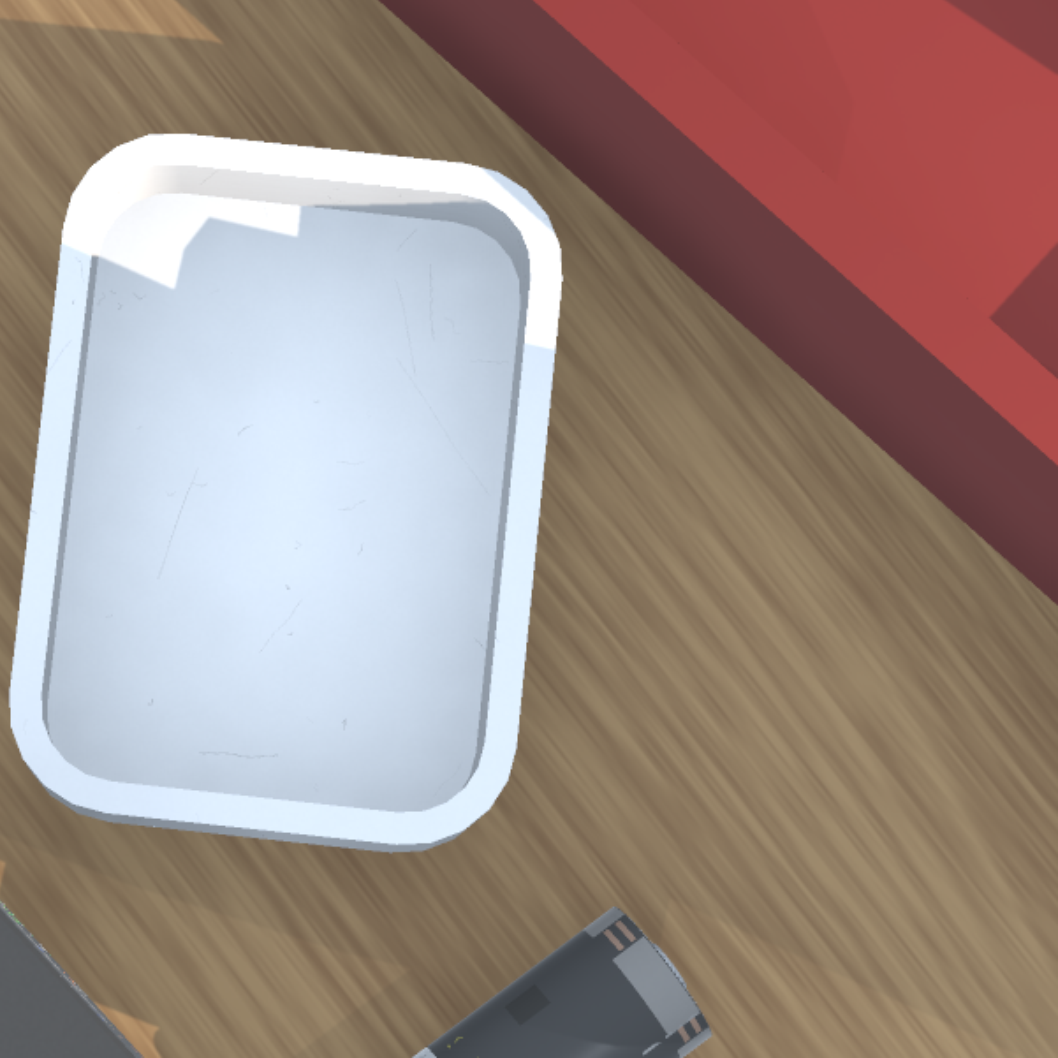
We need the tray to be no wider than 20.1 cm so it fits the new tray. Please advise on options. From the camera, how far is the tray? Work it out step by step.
Actual span ≈ 8.2 cm
Endpoints: (35, 465), (538, 519)
Span in the image = √((538 − 35)² + (519 − 465)²) = 506 px
Focal length ≈ 4240 px
Distance from the camera = focal length × actual span / span in the image = 4240 × 8.2 / 506 = 68.7 cm
